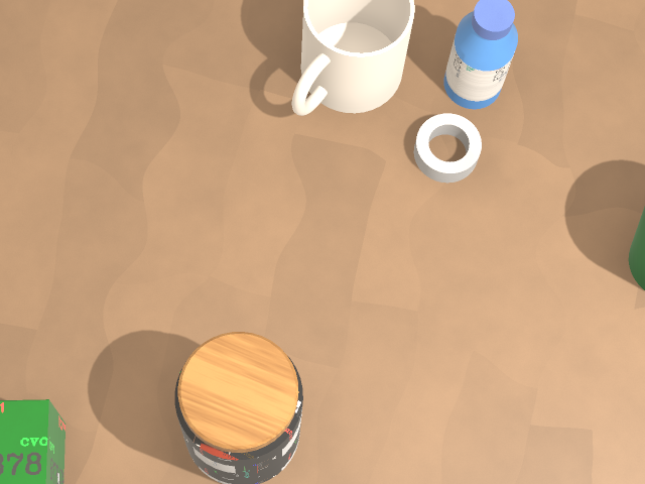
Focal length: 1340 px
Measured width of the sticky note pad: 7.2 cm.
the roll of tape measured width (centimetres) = 5
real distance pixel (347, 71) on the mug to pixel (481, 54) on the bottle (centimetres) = 10
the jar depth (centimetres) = 85.5
